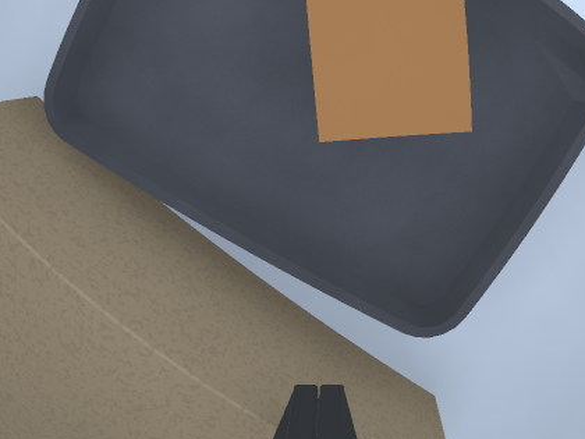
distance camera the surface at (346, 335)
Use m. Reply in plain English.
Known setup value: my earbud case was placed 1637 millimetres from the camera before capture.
Around 0.21 m.
